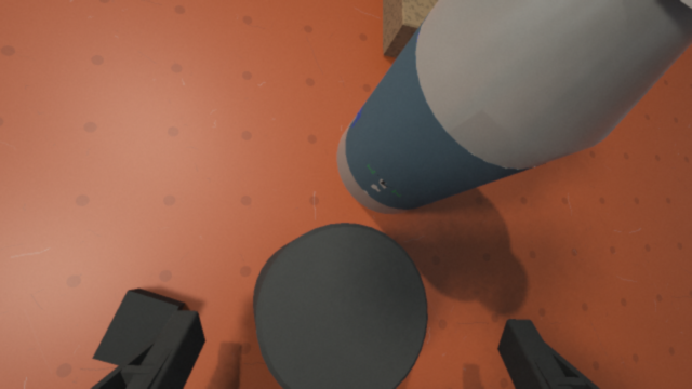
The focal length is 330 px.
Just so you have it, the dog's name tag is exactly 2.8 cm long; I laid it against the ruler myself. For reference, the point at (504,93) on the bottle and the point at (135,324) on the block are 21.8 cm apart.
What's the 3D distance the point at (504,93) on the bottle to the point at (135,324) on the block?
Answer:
No need to estimate: it's 21.8 cm.
